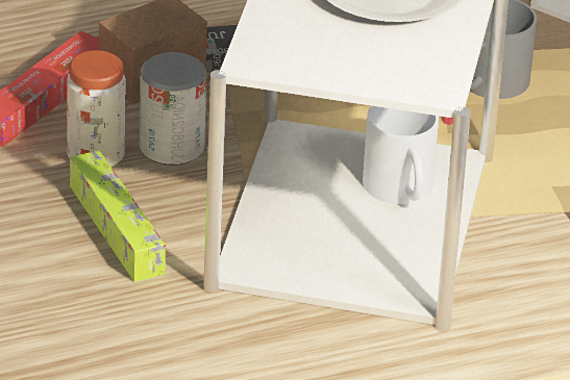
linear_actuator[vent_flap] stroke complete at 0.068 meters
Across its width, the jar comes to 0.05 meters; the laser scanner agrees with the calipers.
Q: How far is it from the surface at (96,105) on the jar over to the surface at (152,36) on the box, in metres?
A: approximately 0.14 meters
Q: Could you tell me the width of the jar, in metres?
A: 0.05 meters
